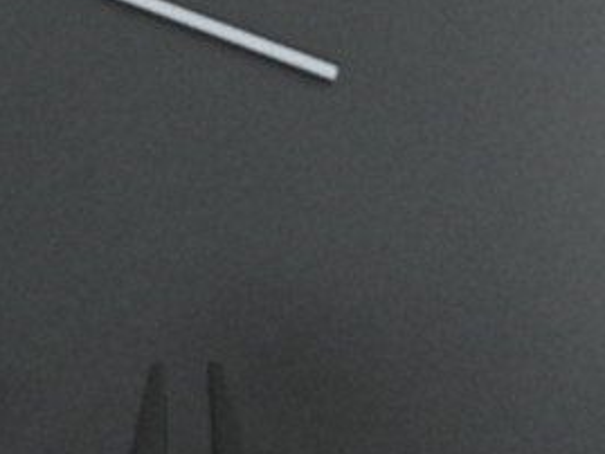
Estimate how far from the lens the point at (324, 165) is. 20.8 centimeters
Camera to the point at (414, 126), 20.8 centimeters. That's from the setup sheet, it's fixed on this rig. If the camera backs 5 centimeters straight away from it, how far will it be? 25.8 centimeters
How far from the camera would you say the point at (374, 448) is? 20.9 centimeters
